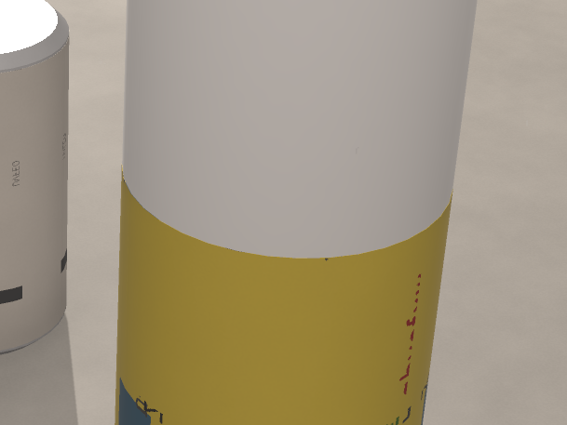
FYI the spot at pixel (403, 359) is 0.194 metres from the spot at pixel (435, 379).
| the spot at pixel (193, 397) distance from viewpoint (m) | 0.482 |
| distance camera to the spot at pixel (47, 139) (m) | 0.638 |
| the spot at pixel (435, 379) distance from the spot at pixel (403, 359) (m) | 0.194 |
